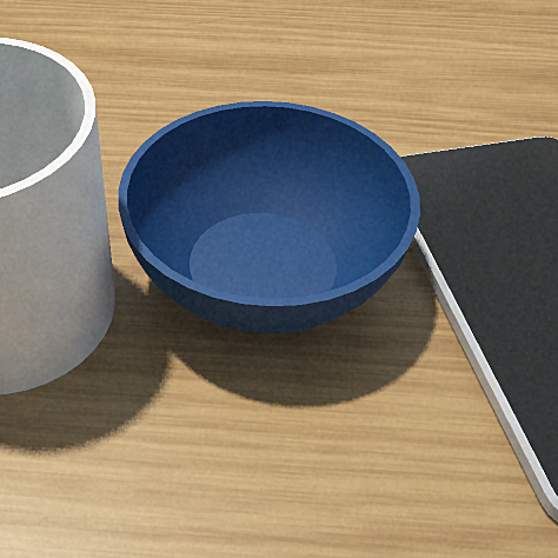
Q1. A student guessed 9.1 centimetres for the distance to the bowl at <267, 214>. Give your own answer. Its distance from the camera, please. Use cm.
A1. 34.8 centimetres.

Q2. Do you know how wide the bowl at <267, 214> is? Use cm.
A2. 9.4 centimetres.

